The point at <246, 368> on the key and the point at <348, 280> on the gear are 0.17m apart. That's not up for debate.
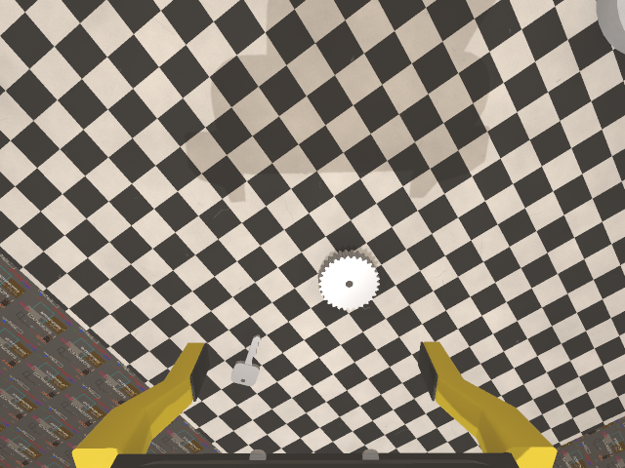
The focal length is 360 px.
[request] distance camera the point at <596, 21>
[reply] Roughly 0.319m
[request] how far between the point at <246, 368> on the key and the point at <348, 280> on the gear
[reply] 0.17m
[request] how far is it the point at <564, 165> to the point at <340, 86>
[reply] Roughly 0.24m
